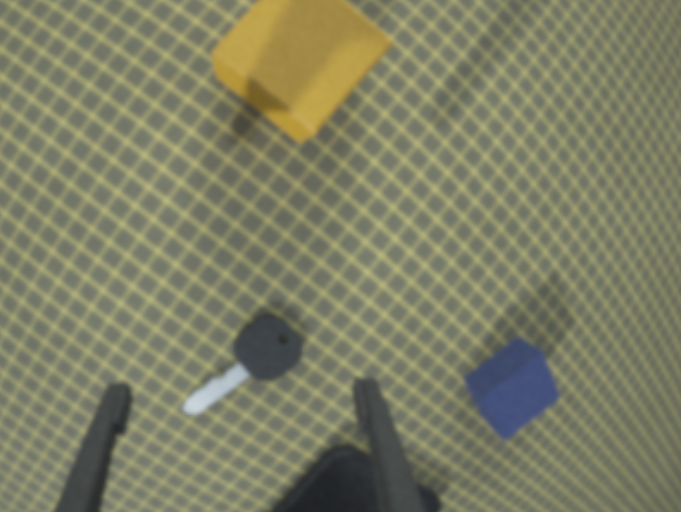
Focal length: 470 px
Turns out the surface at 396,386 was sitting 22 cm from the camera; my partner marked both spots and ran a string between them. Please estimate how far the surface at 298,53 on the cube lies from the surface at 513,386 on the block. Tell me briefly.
Straight line: 17.1 cm.
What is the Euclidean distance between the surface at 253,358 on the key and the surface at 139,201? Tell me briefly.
8.3 cm
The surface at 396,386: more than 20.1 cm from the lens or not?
yes
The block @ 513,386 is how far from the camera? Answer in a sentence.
The depth is 20.8 cm.
